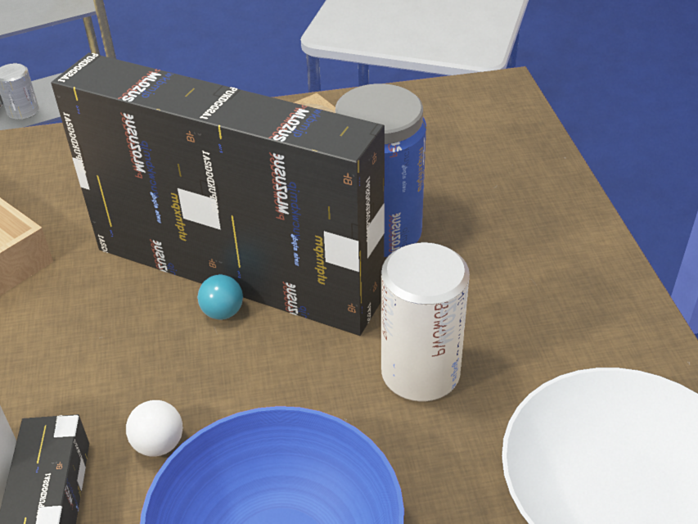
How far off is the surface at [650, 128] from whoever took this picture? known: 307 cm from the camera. 307 cm
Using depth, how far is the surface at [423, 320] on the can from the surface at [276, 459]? Roughly 19 cm
